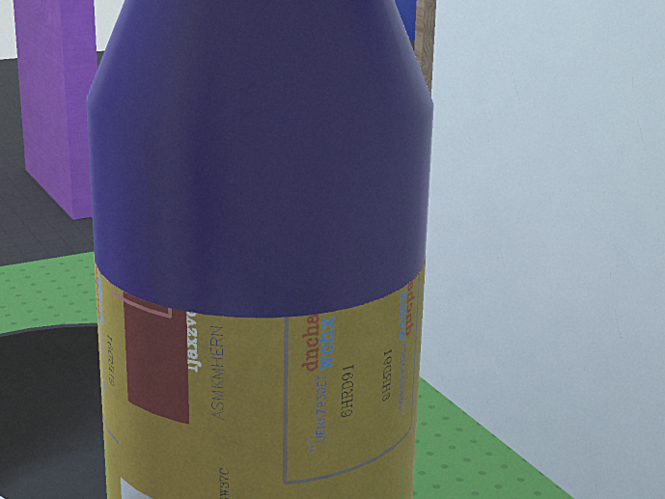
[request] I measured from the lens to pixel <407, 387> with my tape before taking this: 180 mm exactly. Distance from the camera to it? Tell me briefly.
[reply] 180 mm, as you mentioned.
